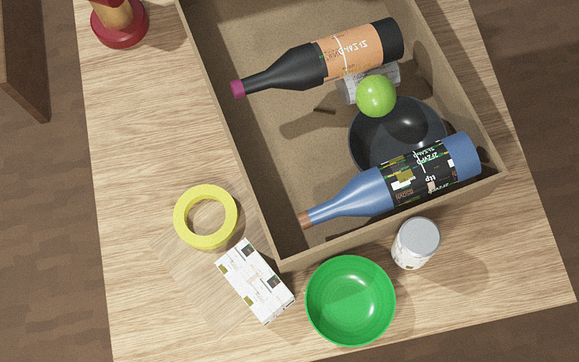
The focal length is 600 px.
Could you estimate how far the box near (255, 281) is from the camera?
around 96.8 centimeters
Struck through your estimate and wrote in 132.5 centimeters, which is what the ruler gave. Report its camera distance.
132.5 centimeters
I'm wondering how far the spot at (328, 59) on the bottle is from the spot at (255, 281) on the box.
around 53 centimeters
